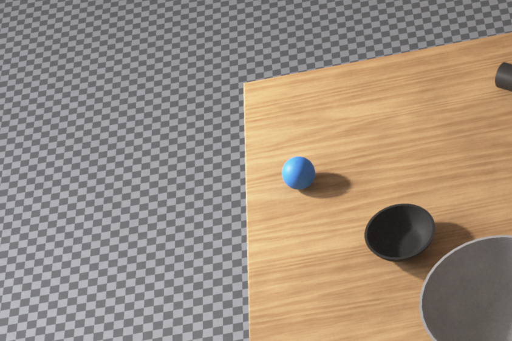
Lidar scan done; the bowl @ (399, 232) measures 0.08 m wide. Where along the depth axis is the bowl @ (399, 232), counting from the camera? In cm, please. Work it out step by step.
Actual size ~ 8.0 cm, as given
Edges: (376, 255), (423, 208)
Size in pixels = sqrt((423 - 376)**2 + (255 - 208)**2) = 66 px
Focal length ~ 1380 px
Depth = focal length * actual size / size in pixels = 1380 * 8.0 / 66 = 167.3 cm
